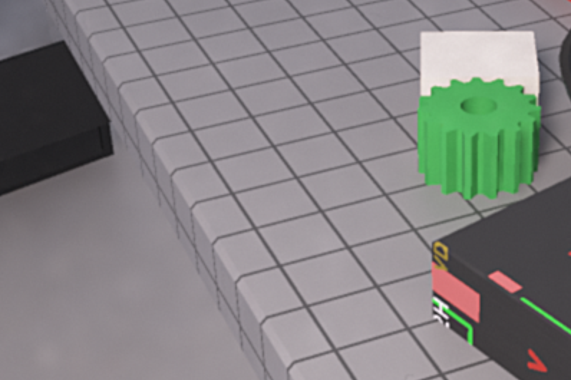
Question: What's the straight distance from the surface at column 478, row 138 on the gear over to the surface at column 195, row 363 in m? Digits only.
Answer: 1.364

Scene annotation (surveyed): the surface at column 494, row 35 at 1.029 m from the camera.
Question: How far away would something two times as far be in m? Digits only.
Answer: 2.058

